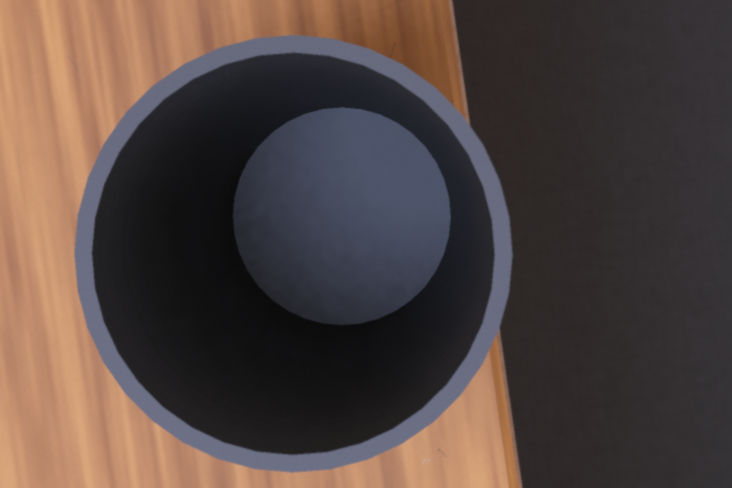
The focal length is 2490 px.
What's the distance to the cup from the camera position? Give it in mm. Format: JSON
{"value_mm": 530}
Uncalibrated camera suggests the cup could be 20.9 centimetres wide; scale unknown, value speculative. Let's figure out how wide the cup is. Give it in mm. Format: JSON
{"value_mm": 74}
